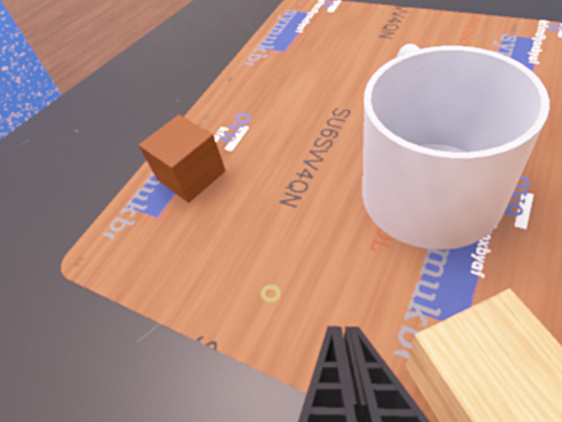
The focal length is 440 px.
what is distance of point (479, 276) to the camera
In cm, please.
24.6 cm
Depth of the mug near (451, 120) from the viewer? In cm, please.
28.5 cm
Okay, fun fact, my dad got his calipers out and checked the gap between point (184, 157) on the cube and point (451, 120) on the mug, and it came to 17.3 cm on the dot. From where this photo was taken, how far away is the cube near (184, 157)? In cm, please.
27.9 cm
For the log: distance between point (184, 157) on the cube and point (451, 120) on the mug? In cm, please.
17.3 cm
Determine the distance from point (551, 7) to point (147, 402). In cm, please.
44.4 cm
